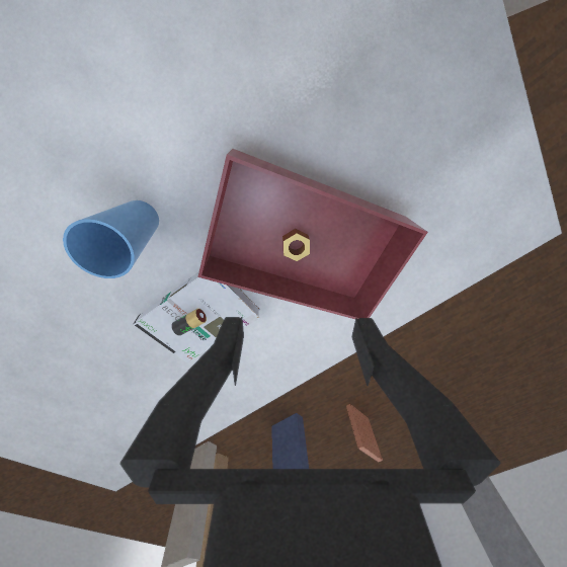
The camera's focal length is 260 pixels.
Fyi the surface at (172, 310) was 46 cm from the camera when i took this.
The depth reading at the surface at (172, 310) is 46 cm.
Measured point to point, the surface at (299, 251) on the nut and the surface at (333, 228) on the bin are 6.6 cm apart.
